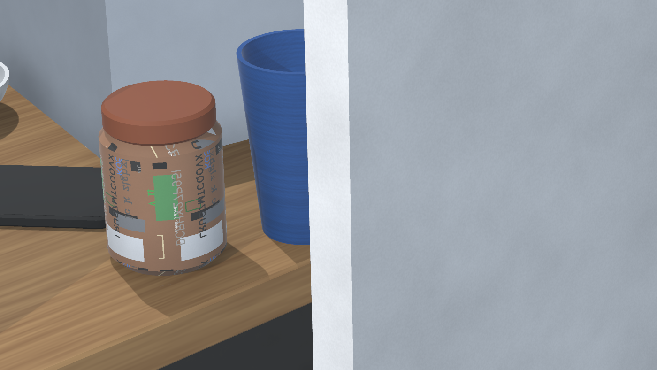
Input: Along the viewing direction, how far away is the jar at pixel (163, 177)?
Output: About 99.1 cm
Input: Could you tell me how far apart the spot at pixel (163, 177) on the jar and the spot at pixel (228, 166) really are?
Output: About 17.3 cm
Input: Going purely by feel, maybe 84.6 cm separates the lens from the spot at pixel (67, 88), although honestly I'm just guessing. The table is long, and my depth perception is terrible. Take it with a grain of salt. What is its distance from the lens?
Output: About 119.8 cm
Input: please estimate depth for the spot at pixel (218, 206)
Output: About 102.2 cm
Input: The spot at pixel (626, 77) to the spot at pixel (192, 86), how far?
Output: About 45.4 cm
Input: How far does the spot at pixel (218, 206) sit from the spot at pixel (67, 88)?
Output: About 22.3 cm
